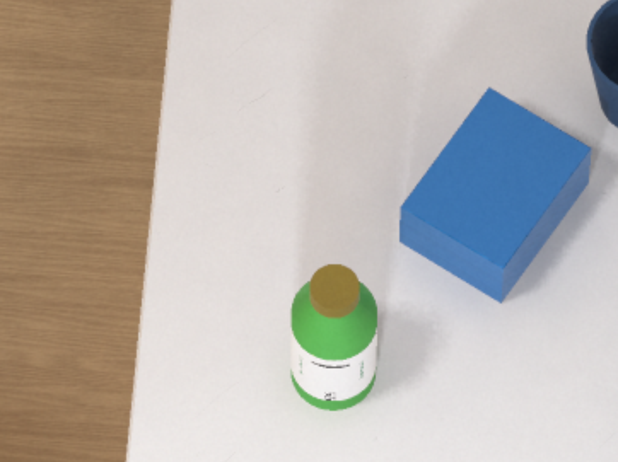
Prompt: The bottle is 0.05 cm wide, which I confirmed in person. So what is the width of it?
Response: About 0.05 metres, going by the photo. Is 0.05 cm a typo?

